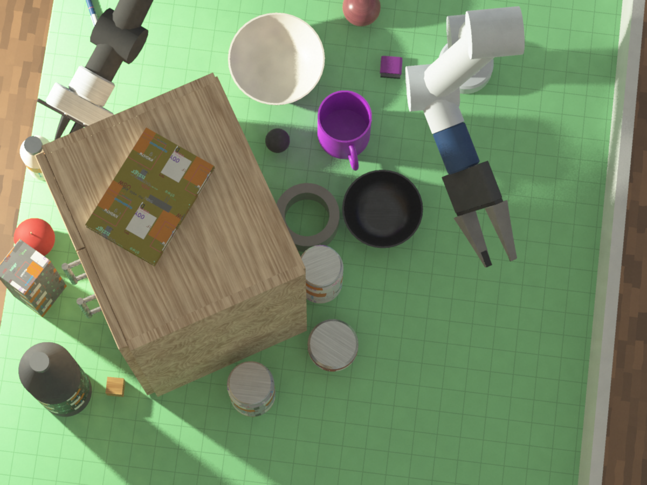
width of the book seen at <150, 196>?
about 0.12 m
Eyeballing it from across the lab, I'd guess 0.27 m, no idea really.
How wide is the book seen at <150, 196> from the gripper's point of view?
about 0.12 m
